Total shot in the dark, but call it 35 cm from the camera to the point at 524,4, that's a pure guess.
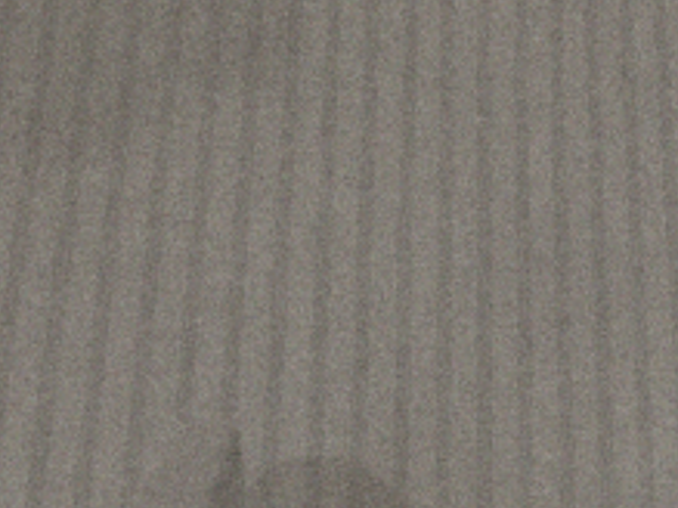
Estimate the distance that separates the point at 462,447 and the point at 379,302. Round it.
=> 4 cm.
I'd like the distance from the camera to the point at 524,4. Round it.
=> 38 cm.
